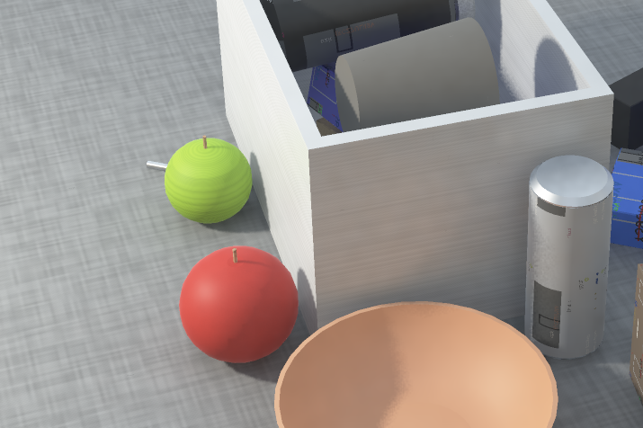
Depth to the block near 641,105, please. It's about 1.319 metres away.
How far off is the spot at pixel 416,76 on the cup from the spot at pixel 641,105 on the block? Roughly 0.273 metres in a straight line.
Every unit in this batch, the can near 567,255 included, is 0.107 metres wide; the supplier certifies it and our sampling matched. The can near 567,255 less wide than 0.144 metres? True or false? true
